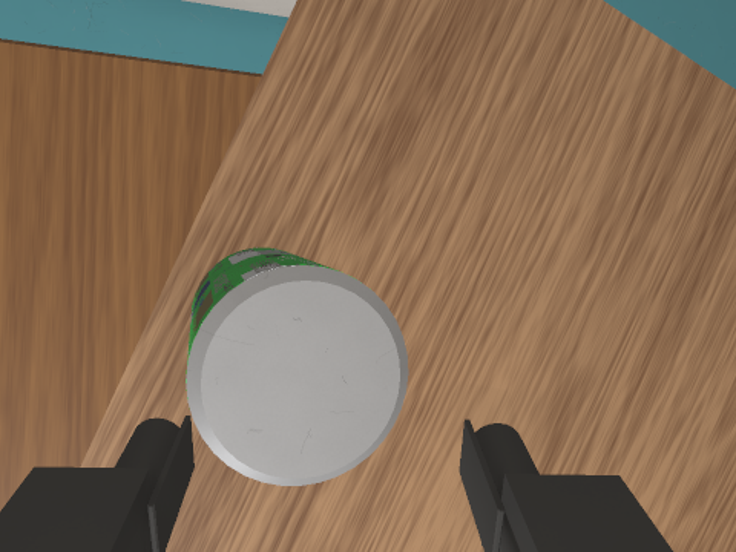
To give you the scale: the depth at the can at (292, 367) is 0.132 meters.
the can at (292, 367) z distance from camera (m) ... 0.132
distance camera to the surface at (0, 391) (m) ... 0.202
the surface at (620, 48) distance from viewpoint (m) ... 0.258
